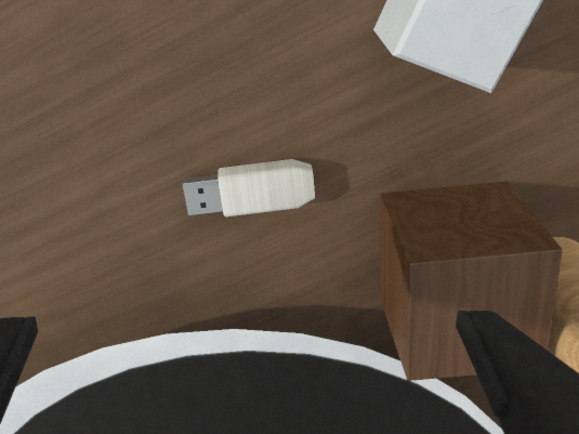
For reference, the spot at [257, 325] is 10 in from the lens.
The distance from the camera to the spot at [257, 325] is 10 in.
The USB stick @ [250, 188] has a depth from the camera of 8.6 in.
